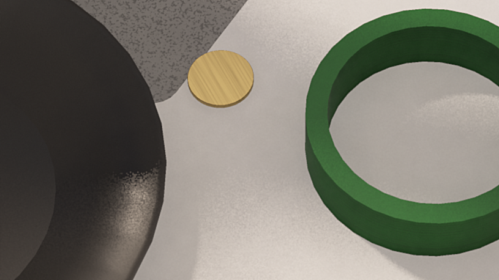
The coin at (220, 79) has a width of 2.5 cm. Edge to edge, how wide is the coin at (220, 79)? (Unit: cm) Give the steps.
Real size = 2.5 cm (as stated)
No estimate is needed, so the answer is 2.5 cm.
